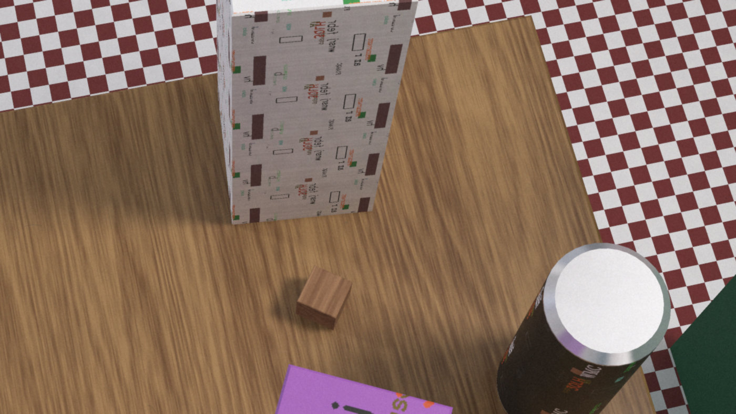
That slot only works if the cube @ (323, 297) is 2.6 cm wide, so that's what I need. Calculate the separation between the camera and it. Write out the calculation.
Actual size: about 2.1 cm
Opposite edges: (303, 288), (344, 306)
Size in pixels = sqrt((344 - 303)^2 + (306 - 288)^2) = 45 px
Focal length: about 1600 px
Depth = focal length * actual size / size in pixels = 1600 * 2.1 / 45 = 74.7 cm
